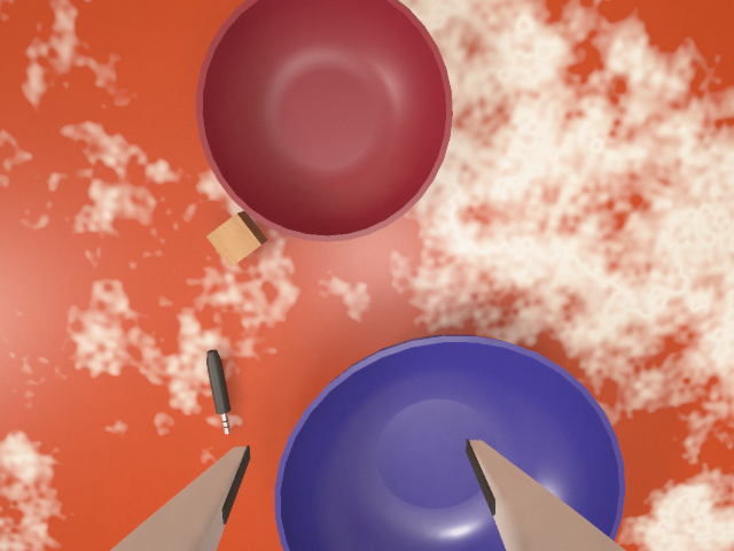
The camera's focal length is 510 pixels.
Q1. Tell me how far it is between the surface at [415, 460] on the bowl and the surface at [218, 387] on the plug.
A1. approximately 12.2 centimetres

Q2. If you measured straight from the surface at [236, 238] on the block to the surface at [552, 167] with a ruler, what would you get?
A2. approximately 16.9 centimetres

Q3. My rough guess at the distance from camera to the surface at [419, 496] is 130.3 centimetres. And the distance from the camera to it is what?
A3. approximately 30.2 centimetres

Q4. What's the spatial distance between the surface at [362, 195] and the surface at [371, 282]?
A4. approximately 4.9 centimetres

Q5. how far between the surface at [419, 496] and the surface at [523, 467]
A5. approximately 6.4 centimetres

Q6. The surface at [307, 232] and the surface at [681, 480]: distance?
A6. approximately 27.2 centimetres

